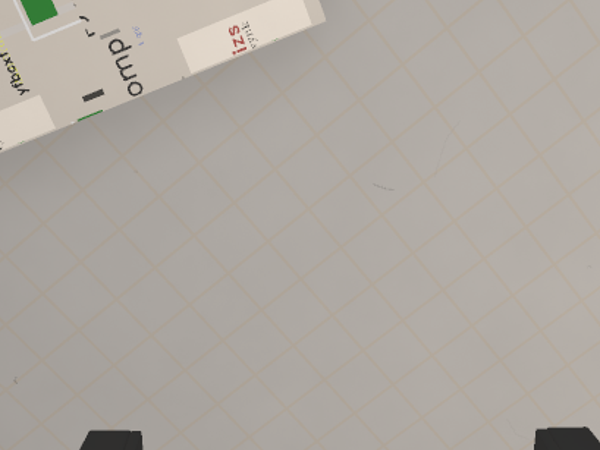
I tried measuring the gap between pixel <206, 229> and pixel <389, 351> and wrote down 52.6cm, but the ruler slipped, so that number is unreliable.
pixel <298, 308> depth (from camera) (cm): 41.2
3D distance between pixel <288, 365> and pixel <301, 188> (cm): 10.4
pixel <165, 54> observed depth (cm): 33.9
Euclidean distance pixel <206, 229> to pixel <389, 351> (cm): 12.7
